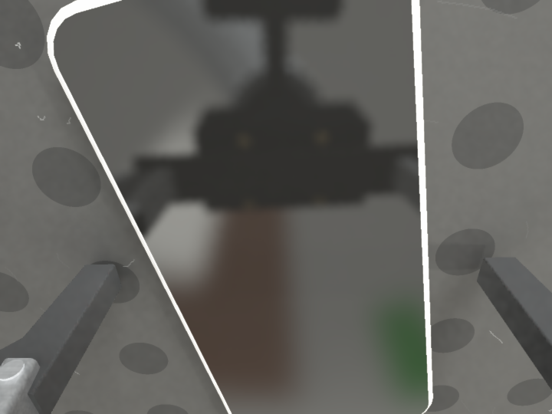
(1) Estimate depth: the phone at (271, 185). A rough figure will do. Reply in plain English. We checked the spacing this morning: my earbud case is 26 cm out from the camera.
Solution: I'd estimate 9 cm.
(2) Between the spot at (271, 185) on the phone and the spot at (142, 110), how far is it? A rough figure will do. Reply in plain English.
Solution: Roughly 3 cm in a straight line.
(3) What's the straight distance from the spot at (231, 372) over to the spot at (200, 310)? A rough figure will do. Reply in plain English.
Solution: Roughly 3 cm in a straight line.
